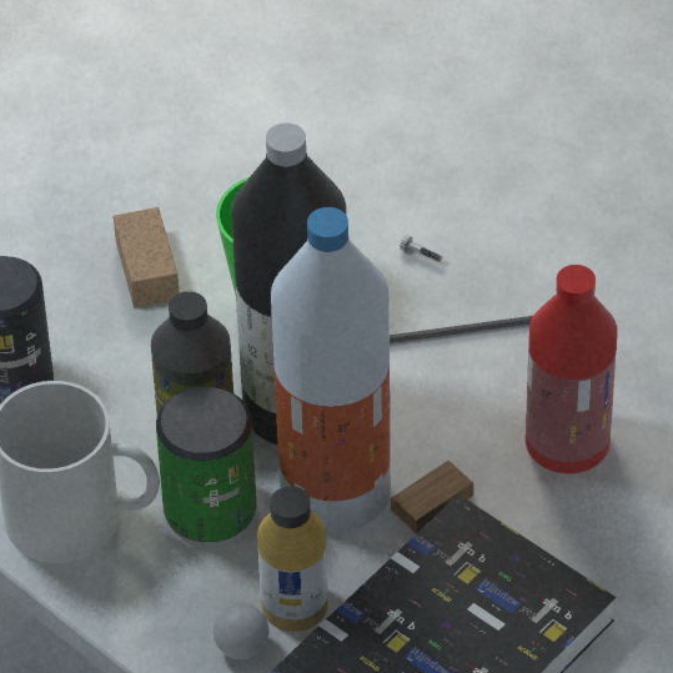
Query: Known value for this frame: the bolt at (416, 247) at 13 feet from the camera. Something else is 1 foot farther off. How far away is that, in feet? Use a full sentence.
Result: That comes to 14 feet.
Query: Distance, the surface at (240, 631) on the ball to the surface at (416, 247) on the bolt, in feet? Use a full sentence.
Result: The surface at (240, 631) on the ball and the surface at (416, 247) on the bolt are 2 feet apart.
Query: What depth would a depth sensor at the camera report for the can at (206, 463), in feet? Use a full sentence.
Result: The camera sees the can at (206, 463) at a depth of 11.8 feet.
